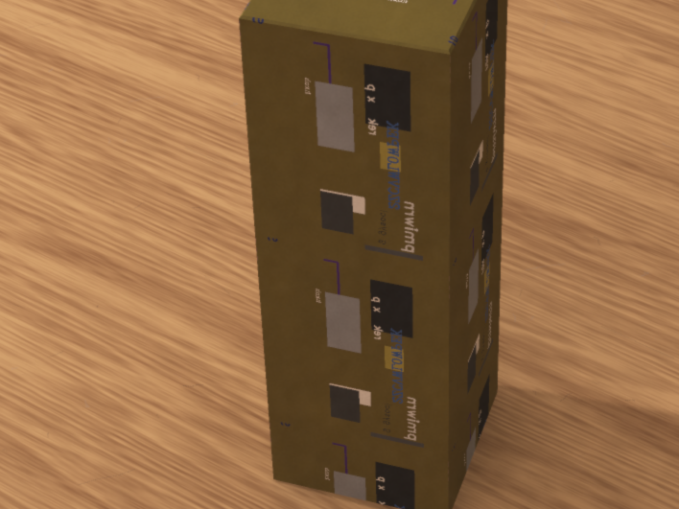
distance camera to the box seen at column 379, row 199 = 0.674 m
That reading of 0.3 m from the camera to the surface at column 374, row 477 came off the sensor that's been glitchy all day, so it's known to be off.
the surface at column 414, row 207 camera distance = 0.671 m
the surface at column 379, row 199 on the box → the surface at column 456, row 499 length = 0.149 m
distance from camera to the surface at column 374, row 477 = 0.763 m
